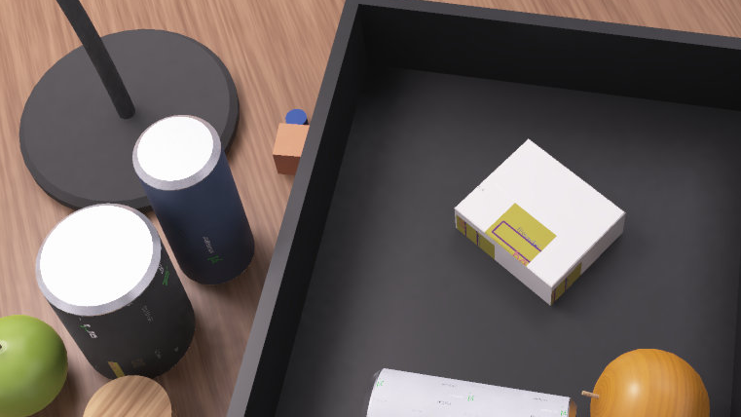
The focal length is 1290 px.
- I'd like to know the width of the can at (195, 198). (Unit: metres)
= 0.052
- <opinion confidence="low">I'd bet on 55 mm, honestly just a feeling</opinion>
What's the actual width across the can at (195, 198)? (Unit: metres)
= 0.052
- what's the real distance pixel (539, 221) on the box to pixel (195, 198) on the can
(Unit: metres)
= 0.226
